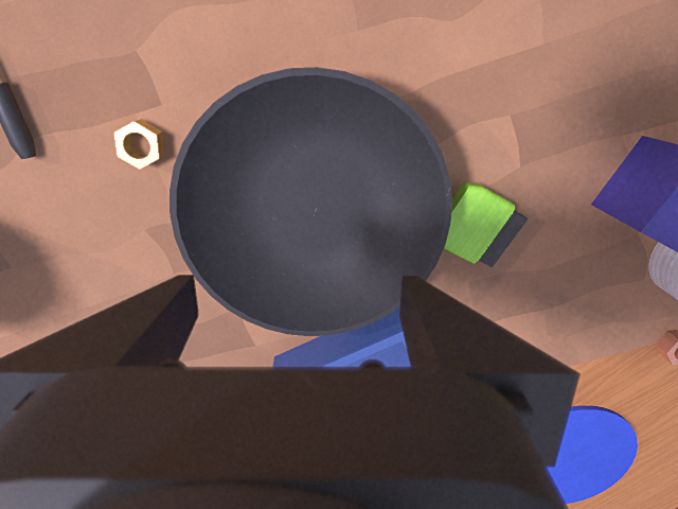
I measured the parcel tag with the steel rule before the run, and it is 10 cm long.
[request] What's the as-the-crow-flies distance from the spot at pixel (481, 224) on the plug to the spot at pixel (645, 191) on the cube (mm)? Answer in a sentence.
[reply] Going straight from the spot at pixel (481, 224) on the plug to the spot at pixel (645, 191) on the cube covers 76 millimetres.
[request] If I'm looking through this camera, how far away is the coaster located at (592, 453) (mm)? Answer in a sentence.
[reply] The camera depth at the coaster located at (592, 453) is 322 millimetres.
